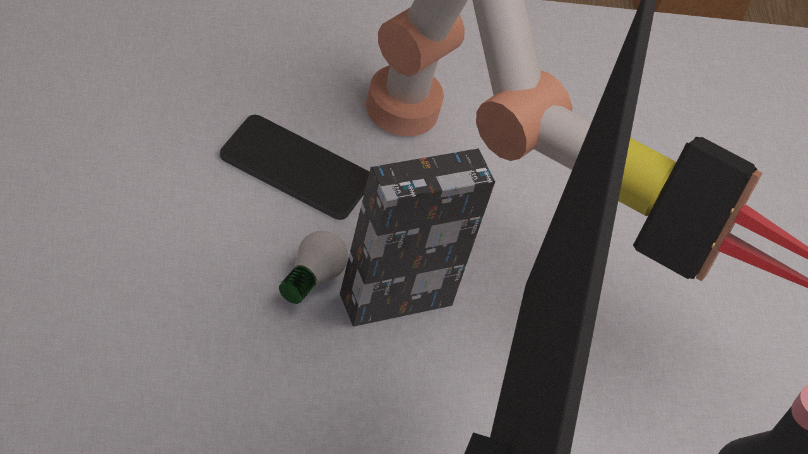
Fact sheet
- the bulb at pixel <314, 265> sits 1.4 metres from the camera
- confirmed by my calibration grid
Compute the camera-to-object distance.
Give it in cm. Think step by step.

Depth = 140.0 cm (as stated)
So the depth is 140.0 cm.
